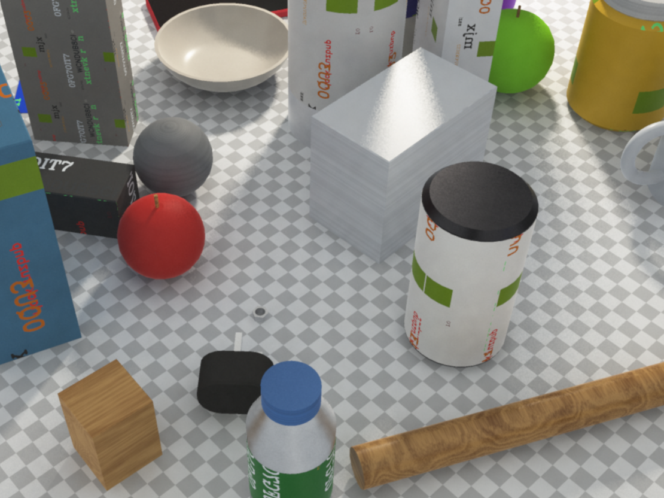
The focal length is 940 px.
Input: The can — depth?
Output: approx. 0.527 m
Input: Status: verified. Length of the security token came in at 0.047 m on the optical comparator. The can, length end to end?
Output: approx. 0.132 m
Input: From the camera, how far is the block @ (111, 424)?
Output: approx. 0.508 m
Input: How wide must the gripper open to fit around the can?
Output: approx. 0.064 m
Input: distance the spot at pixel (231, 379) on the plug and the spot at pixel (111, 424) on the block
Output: approx. 0.08 m
